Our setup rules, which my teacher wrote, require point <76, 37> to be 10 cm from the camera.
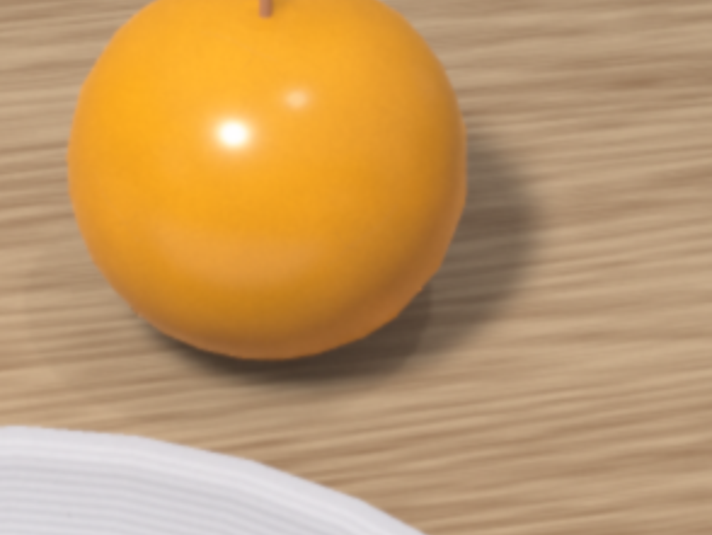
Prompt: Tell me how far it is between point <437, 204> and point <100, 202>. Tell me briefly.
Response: approx 6 cm

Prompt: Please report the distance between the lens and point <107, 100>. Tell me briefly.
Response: Estimated at 60 cm.

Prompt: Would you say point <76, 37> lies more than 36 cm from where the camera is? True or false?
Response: true

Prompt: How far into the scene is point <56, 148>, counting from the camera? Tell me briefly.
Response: I'd estimate 68 cm.

